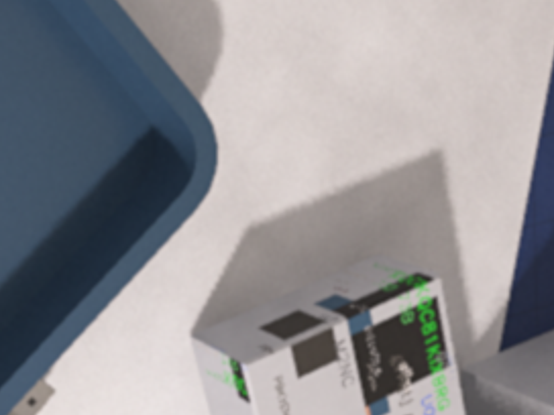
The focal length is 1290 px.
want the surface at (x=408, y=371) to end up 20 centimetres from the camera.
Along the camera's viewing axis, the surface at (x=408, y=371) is 32.5 centimetres out.
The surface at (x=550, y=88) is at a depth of 37.3 centimetres.
